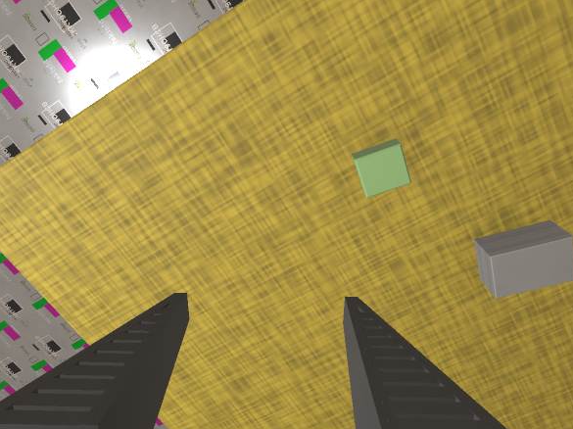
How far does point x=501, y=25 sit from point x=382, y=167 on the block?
approx. 5.9 in
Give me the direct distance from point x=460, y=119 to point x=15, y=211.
approx. 17 in
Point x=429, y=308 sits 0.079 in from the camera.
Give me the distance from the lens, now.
I think there's been a mix-up: it looks like 17.4 in, not 0.079 in.
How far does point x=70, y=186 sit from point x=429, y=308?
approx. 15.1 in
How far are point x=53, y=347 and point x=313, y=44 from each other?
approx. 50.2 in
